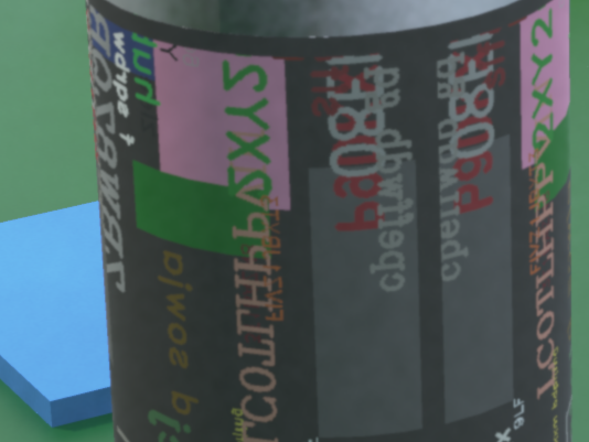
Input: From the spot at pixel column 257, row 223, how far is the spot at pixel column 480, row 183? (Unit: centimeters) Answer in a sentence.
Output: As the crow flies, the spot at pixel column 257, row 223 to the spot at pixel column 480, row 183 is 2.9 centimetres.
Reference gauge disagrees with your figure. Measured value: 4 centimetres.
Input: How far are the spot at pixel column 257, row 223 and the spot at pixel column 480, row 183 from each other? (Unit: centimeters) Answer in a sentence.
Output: Going straight from the spot at pixel column 257, row 223 to the spot at pixel column 480, row 183 covers 4 centimetres.
